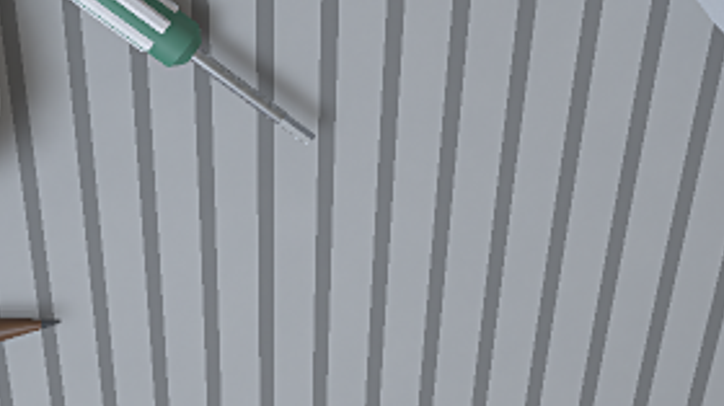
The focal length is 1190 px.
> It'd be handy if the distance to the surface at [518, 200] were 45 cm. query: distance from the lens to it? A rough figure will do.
33 cm
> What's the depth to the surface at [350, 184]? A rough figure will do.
33 cm
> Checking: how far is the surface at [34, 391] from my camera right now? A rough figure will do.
38 cm
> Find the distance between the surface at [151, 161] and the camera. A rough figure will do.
33 cm
